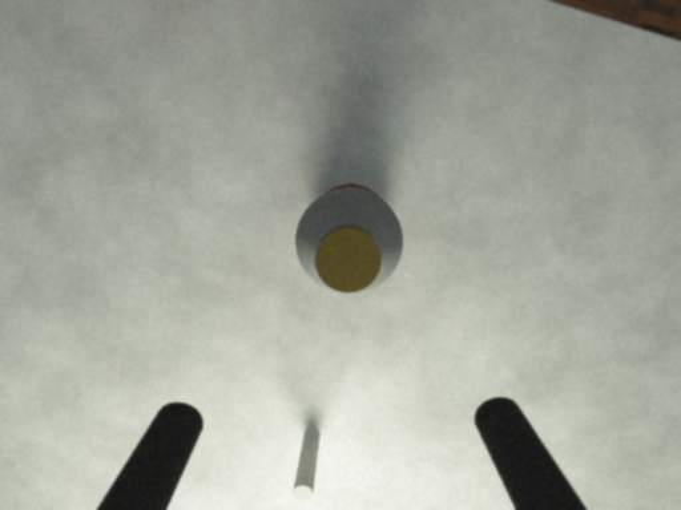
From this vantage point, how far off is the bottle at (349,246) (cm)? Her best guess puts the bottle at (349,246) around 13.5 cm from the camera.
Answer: 16
